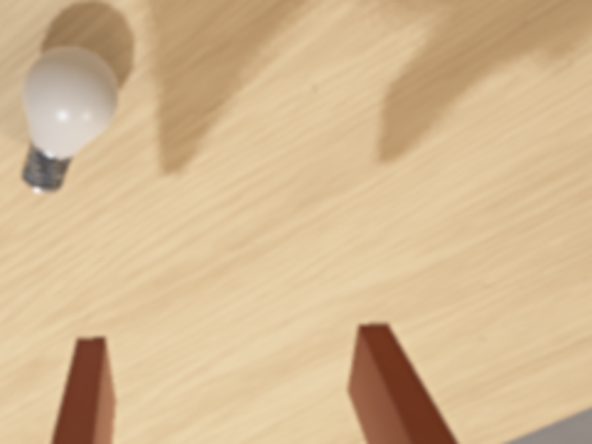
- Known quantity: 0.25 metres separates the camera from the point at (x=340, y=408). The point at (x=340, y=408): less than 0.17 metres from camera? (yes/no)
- No
